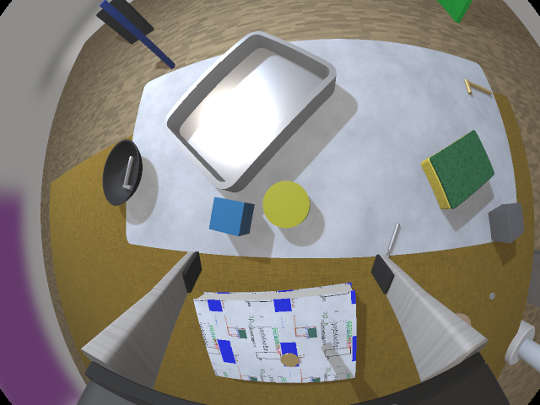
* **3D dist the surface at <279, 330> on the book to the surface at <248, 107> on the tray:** 271 mm
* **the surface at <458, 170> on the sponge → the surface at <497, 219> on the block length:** 105 mm
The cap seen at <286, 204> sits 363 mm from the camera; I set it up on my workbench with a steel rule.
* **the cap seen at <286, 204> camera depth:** 363 mm
